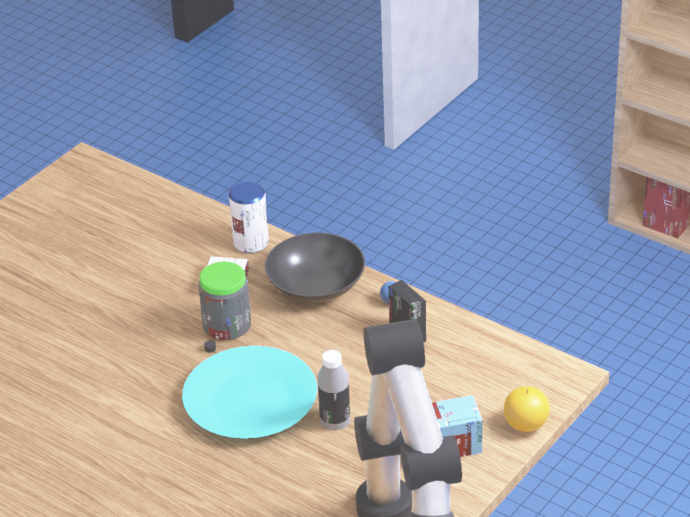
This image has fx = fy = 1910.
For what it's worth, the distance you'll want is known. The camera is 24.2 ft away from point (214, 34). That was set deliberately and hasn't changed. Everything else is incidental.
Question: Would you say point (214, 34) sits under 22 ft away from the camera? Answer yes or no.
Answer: no

